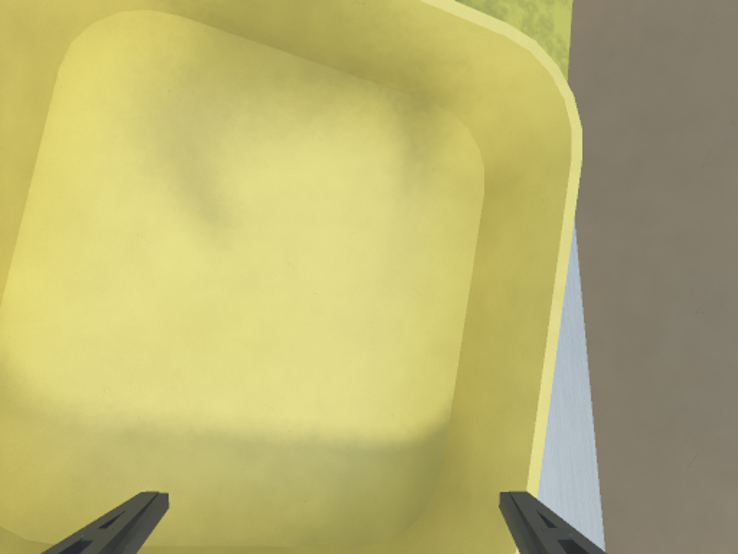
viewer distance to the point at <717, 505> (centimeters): 47.7
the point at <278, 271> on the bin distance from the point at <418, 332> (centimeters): 8.1
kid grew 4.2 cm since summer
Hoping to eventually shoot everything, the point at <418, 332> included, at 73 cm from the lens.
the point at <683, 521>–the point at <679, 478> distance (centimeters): 4.7
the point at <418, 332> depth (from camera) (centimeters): 23.4
